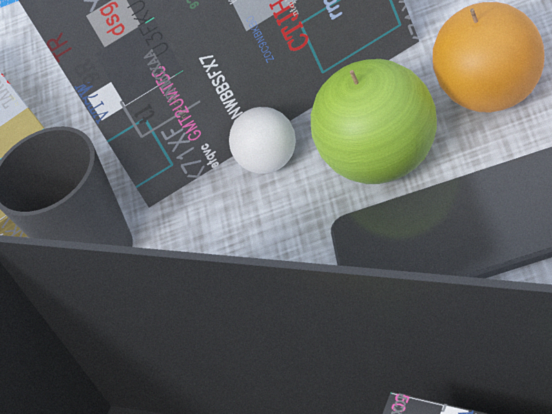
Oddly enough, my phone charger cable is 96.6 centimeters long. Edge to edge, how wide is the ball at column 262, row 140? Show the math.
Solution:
Distance ≈ 103.7 cm
Edge pixels: (238, 117), (285, 163)
Size in pixels = √((285 - 238)² + (163 - 117)²) = 66 px
Focal length ≈ 1630 px
Real size = distance · size in pixels / focal length = 103.7 · 66 / 1630 = 4.2 cm
